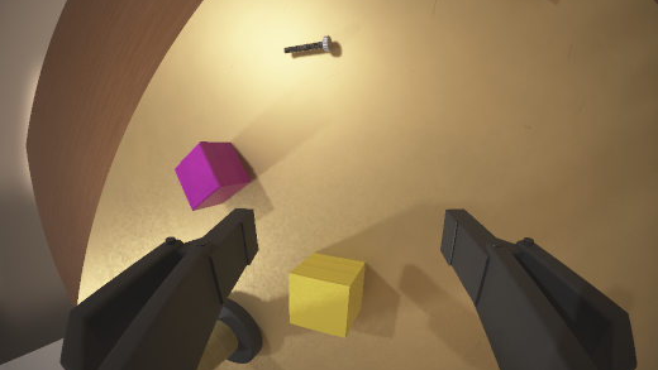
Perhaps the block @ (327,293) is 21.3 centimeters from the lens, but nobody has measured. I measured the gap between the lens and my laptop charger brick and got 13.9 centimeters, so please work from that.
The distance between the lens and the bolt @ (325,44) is 21.8 centimeters.
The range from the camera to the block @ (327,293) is 20.3 centimeters.
